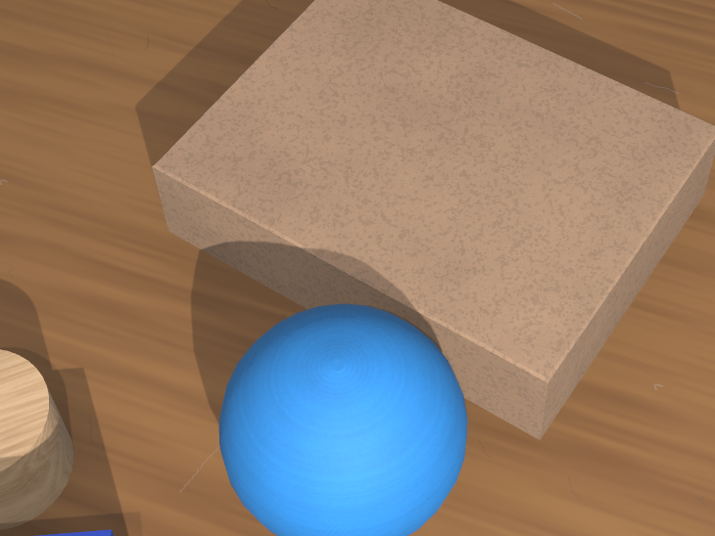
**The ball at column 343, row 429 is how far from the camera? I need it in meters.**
0.337 m.

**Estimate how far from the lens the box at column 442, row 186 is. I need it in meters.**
0.413 m.

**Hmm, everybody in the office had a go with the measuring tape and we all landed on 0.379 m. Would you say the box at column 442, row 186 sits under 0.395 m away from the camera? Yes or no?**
Yes.

